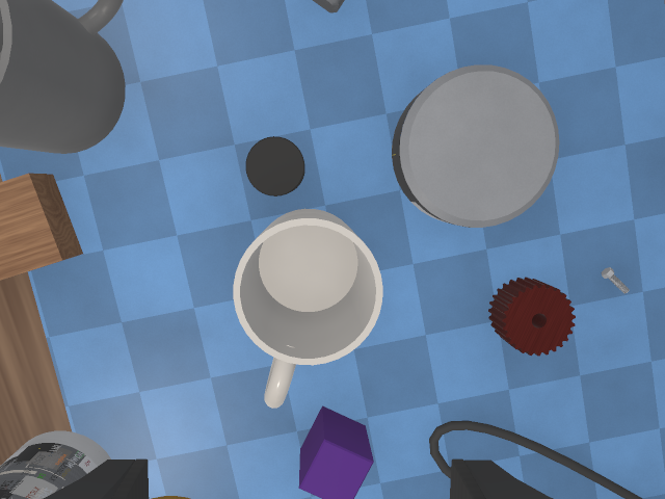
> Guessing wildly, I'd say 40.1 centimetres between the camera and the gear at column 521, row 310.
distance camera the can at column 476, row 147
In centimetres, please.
27
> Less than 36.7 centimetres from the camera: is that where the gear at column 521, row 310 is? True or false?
true
